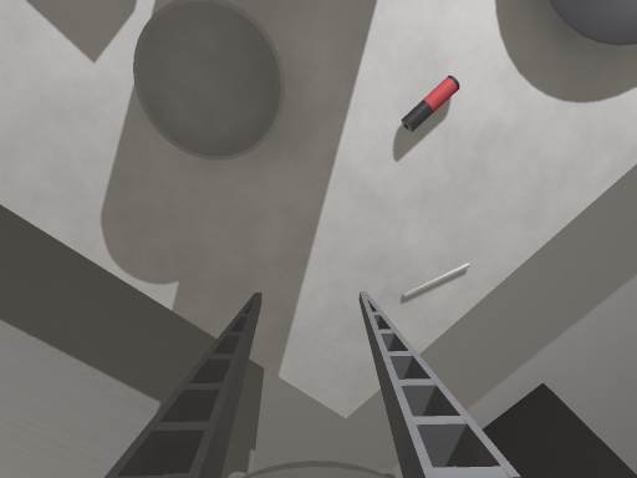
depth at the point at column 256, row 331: 12.8 in
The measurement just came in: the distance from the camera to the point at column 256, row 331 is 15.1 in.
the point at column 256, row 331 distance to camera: 15.1 in
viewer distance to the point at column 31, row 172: 11.8 in
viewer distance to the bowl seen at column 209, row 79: 11.1 in
